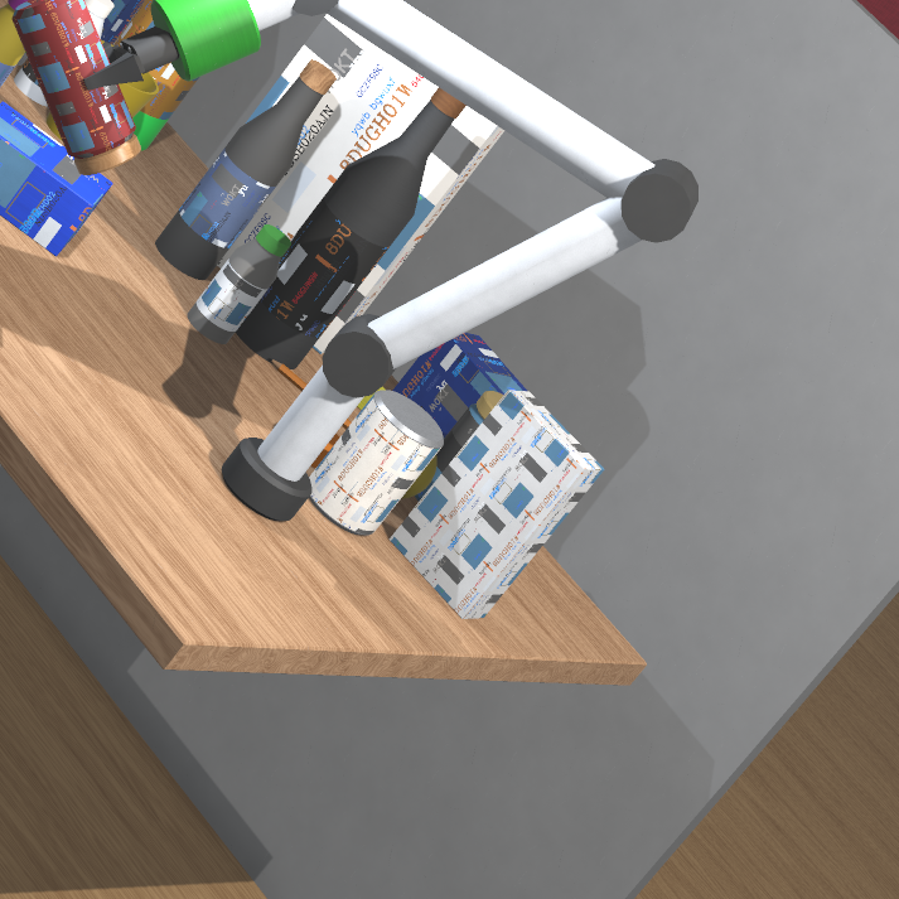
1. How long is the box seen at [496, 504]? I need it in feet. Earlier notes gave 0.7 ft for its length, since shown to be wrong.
0.6 ft
